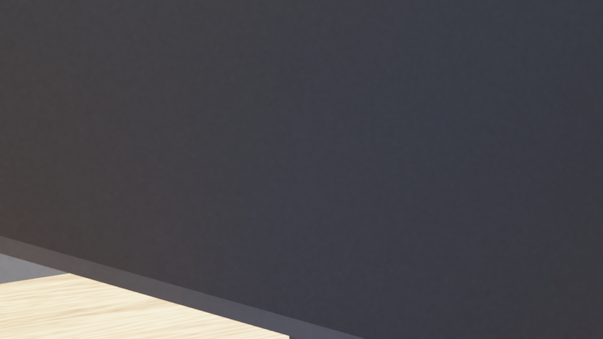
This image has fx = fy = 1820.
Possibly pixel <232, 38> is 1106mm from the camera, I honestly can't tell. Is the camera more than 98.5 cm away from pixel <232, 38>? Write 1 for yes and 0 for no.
0
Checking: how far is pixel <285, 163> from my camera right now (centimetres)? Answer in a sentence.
The range from the camera to pixel <285, 163> is 81.6 cm.
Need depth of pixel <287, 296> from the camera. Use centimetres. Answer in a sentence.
The distance from the camera to pixel <287, 296> is 85.1 cm.
